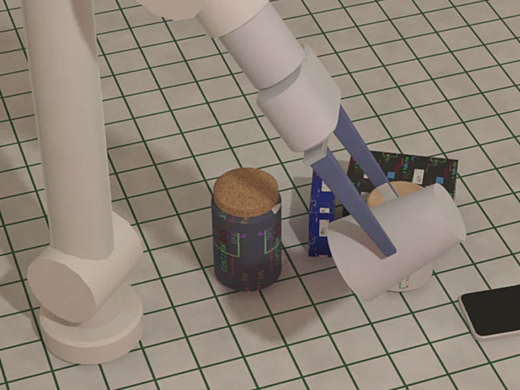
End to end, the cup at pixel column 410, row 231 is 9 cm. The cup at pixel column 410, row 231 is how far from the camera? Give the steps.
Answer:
True size = 9.0 cm (as stated)
Edge pixels: (337, 268), (457, 208)
Apparent size = √((457 - 337)² + (268 - 208)²) = 134 px
Focal length ≈ 1550 px
Depth = focal length × true size / apparent size = 1550 × 9.0 / 134 = 104.1 cm
